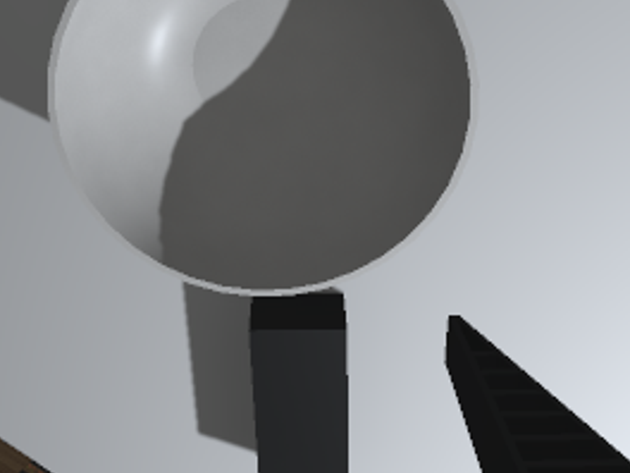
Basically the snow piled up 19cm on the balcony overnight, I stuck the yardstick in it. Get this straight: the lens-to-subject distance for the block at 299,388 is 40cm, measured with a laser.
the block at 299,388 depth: 40cm
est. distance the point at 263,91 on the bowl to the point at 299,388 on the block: 14.7cm
